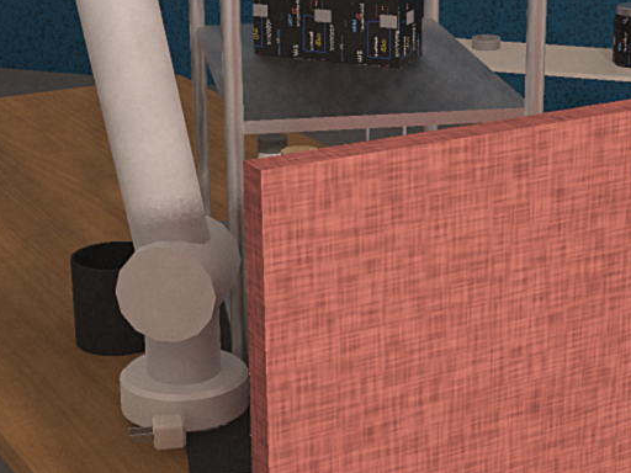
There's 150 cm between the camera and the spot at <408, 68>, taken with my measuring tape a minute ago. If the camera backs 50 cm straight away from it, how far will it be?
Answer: 200 cm
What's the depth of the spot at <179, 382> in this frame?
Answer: 130.1 cm
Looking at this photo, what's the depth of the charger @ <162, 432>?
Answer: 126 cm
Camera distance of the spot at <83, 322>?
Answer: 145.9 cm
